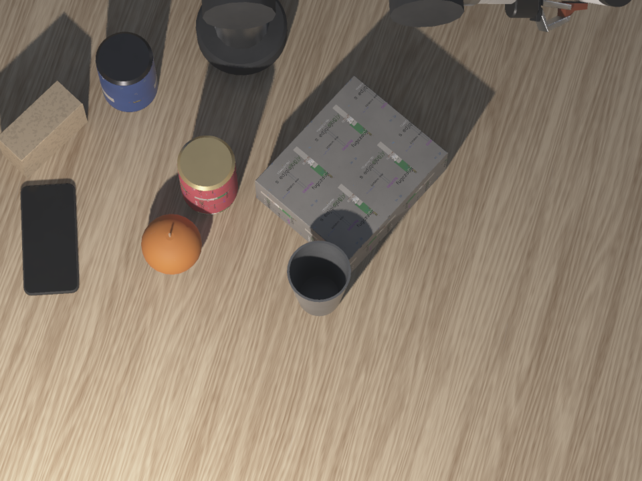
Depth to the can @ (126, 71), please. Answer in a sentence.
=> The can @ (126, 71) sits about 3.29 m away.
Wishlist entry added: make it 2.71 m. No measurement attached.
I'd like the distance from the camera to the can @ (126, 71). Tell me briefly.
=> About 3.29 m from the camera.
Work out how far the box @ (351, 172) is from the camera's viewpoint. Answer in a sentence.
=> The box @ (351, 172) sits about 3.29 m away.
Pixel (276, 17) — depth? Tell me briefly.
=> 3.39 m from the camera.
